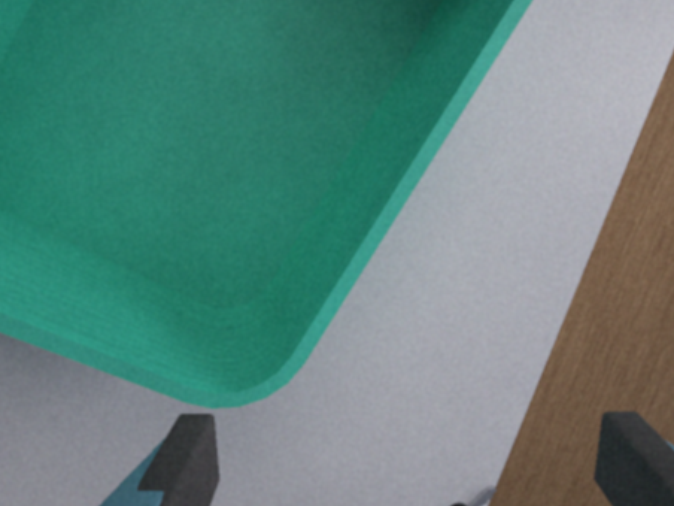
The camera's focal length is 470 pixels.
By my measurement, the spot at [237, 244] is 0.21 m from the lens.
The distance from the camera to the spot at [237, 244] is 0.21 m.
